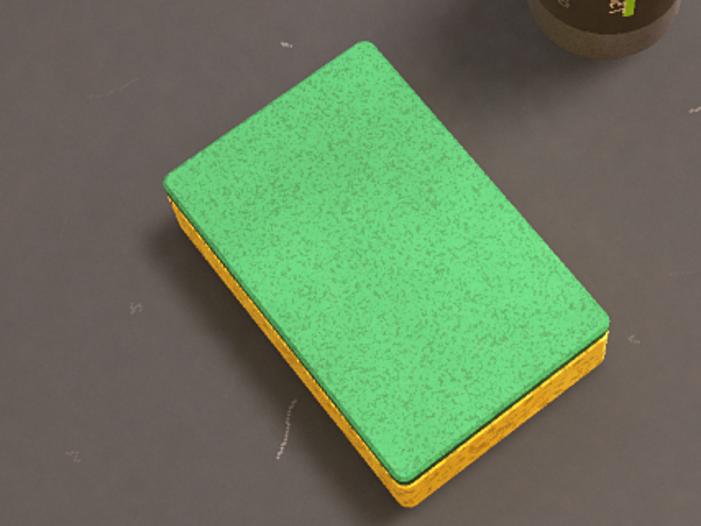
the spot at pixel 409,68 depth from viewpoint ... 53.6 cm.
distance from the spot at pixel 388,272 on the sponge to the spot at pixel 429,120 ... 4.4 cm.
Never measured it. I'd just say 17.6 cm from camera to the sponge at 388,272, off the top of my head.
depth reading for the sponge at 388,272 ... 48.2 cm.
